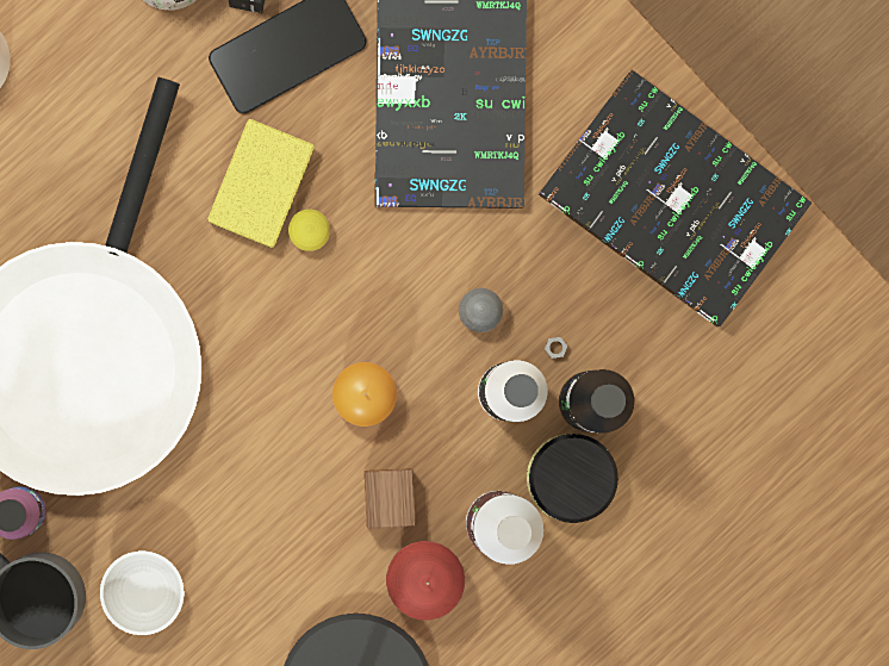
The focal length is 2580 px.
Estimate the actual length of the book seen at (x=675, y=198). 0.7 feet
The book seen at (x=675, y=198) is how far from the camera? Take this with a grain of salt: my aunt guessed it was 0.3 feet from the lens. 8.1 feet
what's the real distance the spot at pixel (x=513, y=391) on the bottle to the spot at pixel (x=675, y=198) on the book 0.9 feet
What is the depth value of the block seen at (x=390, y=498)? 8 feet
